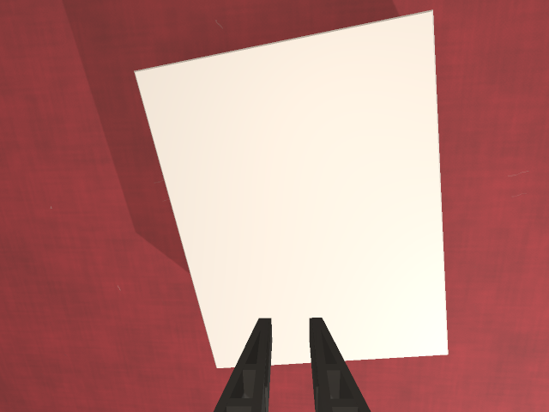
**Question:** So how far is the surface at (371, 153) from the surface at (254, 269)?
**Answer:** 4.2 inches

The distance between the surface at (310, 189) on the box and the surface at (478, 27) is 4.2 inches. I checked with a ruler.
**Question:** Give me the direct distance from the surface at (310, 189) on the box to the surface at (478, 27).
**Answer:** 4.2 inches

